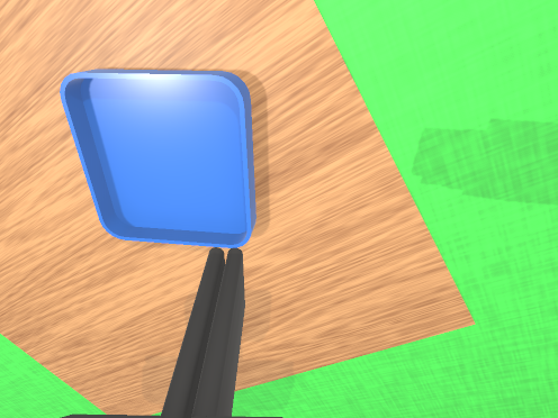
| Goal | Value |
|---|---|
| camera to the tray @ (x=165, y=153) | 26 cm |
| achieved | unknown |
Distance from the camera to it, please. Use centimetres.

19.9 cm

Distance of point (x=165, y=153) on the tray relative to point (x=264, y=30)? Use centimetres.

8.8 cm

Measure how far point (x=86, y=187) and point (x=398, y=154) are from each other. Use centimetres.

19.9 cm

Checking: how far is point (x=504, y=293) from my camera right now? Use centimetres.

21.8 cm

